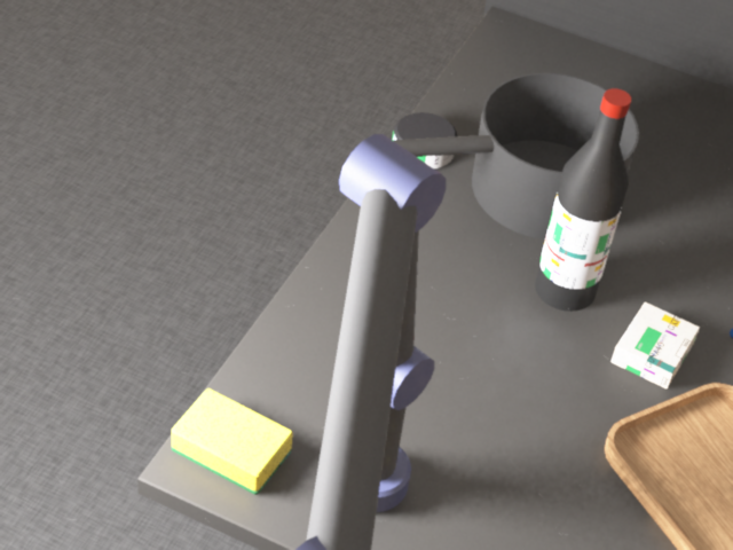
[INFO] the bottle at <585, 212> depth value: 1.6 m
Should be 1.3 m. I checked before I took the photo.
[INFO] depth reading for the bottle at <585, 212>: 1.3 m
